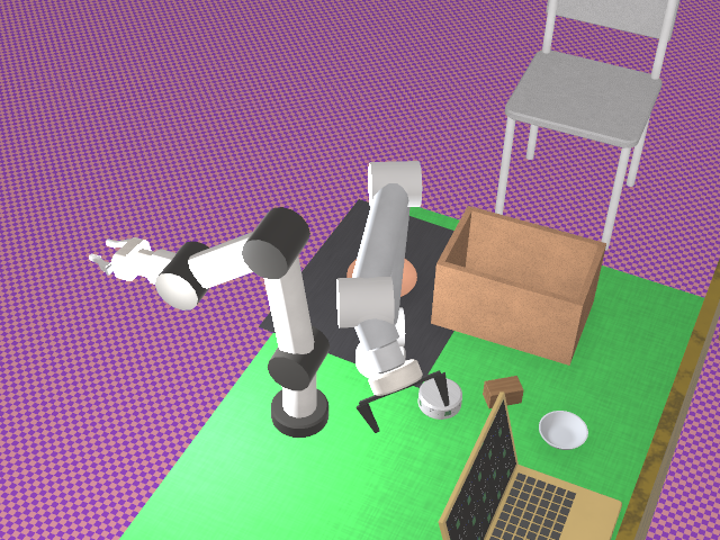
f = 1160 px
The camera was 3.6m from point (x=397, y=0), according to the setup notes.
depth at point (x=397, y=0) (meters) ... 3.6
